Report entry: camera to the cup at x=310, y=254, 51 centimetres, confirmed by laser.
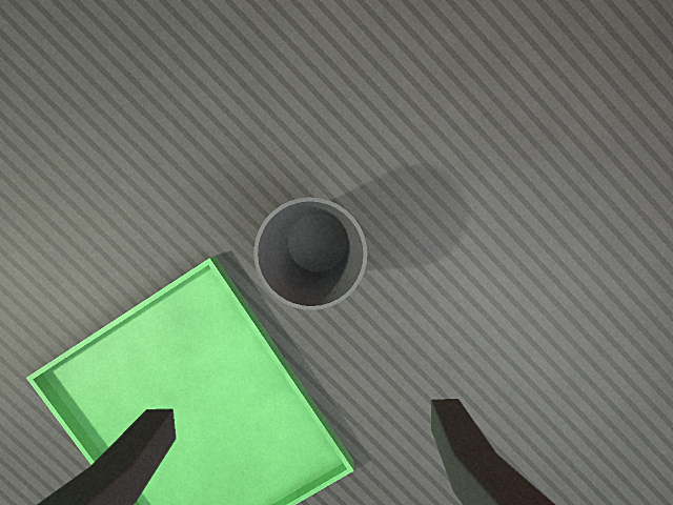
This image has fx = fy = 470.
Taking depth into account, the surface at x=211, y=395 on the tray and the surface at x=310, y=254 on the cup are 20 centimetres apart.
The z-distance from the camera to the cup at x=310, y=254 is 51 centimetres.
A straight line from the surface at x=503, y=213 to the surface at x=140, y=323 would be 42 centimetres long.
